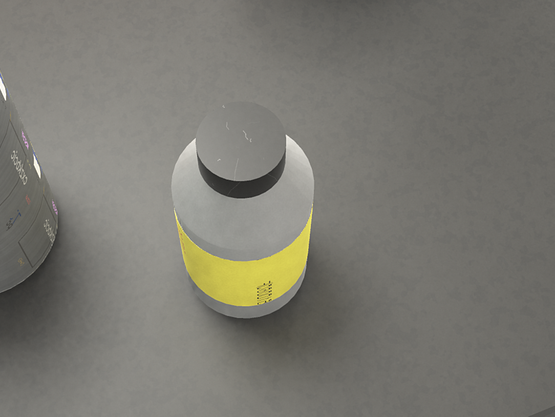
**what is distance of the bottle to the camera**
~33.9 centimetres

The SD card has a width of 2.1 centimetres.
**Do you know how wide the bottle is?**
~4.9 centimetres

